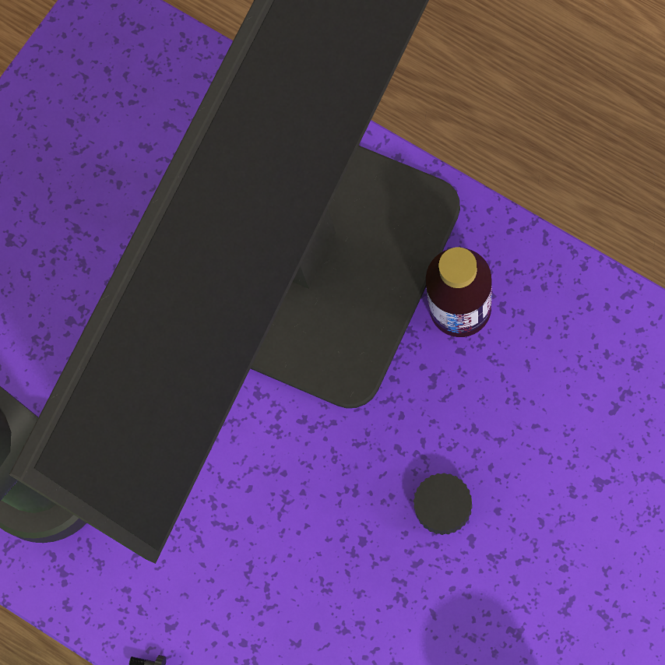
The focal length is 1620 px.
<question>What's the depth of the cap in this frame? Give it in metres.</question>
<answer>1.334</answer>
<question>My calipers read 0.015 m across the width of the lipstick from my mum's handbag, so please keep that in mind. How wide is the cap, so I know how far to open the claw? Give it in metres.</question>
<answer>0.047</answer>
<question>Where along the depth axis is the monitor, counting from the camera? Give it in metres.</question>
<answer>1.129</answer>
